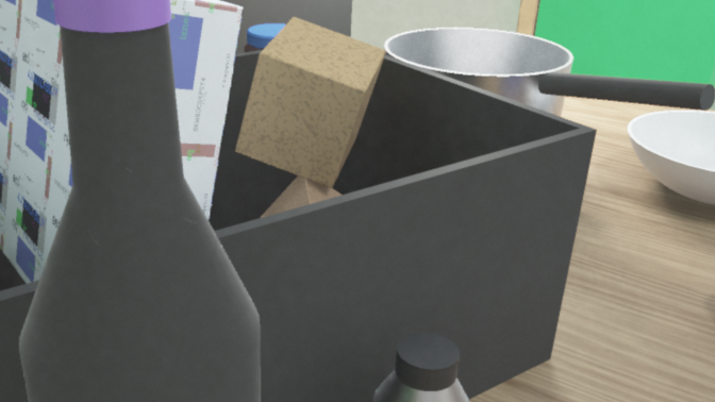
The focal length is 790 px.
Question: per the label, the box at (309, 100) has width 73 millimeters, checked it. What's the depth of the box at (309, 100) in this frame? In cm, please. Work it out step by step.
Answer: Real size = 7.3 cm, as given
Opposite edges: (253, 80), (361, 120)
Apparent size = √((361 - 253)² + (120 - 80)²) = 115 px
Depth = focal length · real size / apparent size = 790 · 7.3 / 115 = 50.1 cm
